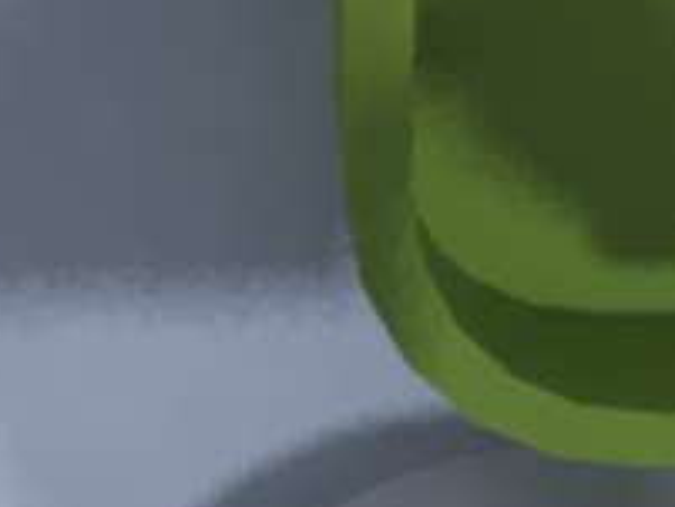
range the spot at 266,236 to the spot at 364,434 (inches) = 1.1
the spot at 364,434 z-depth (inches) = 7.2
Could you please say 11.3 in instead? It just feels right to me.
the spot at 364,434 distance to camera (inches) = 7.2
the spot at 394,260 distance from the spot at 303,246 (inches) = 1
